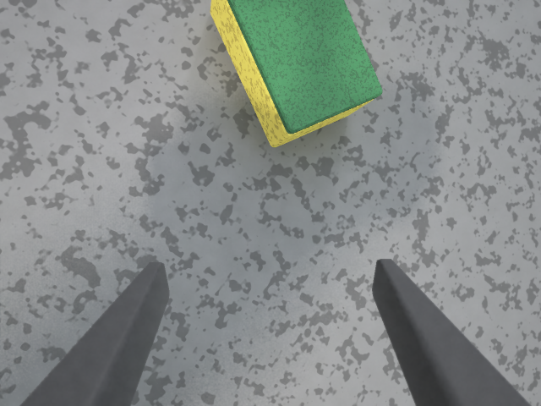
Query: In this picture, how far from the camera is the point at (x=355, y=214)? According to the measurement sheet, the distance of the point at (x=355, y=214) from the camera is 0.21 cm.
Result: 0.21 cm can't be right. It looks like about 22 cm.
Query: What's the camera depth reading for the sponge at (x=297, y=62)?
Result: 17.2 cm.
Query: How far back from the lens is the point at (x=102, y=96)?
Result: 18.7 cm.
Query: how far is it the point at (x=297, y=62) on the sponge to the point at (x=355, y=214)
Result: 10.1 cm.
